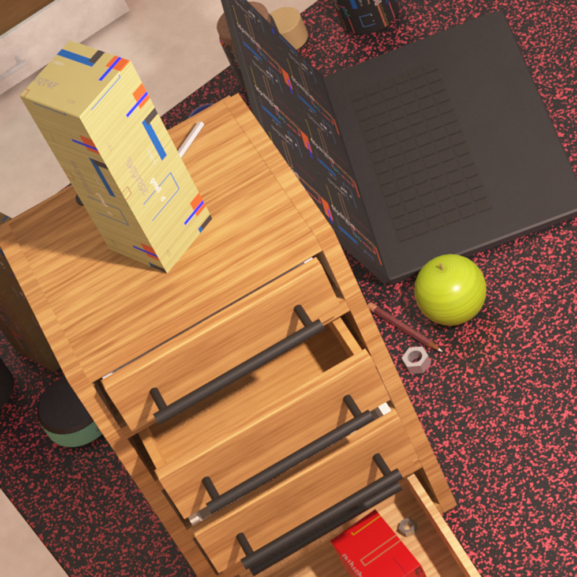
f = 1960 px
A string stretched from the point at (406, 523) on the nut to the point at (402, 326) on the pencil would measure 0.3 metres.
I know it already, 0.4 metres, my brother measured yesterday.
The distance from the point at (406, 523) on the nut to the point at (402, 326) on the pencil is 0.4 metres.
